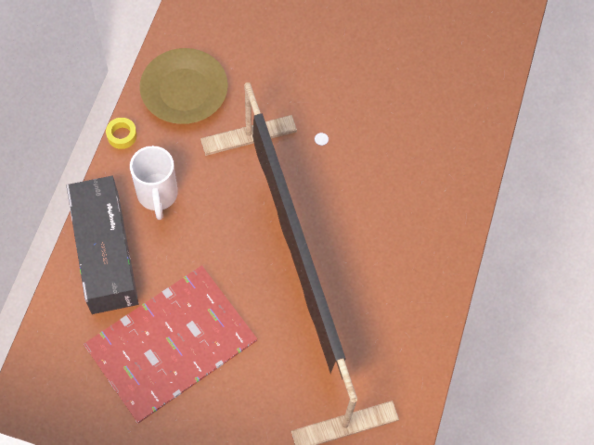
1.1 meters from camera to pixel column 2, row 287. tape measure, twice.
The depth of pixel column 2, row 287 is 1.1 meters.
